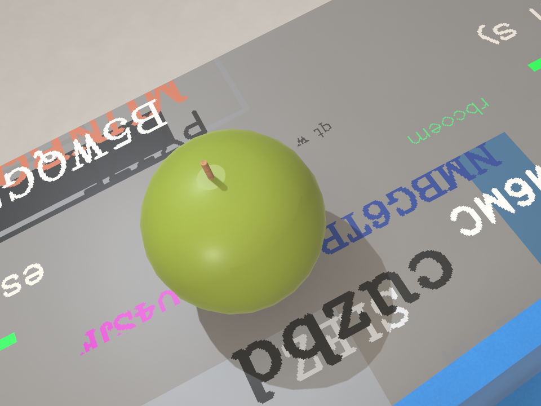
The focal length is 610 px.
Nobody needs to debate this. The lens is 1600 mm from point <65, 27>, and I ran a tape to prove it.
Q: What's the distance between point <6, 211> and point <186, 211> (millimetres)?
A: Approx. 161 mm
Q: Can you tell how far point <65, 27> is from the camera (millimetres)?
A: 1600 mm
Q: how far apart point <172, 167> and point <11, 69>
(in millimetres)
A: Approx. 1483 mm
